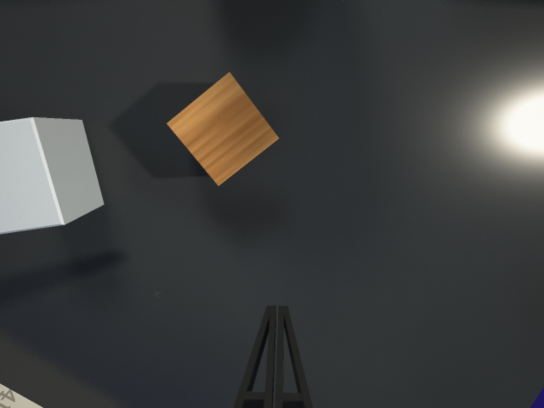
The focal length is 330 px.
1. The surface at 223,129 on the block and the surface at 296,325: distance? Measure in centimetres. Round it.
11
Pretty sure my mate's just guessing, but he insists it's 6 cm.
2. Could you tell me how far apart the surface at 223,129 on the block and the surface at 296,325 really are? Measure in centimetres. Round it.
11
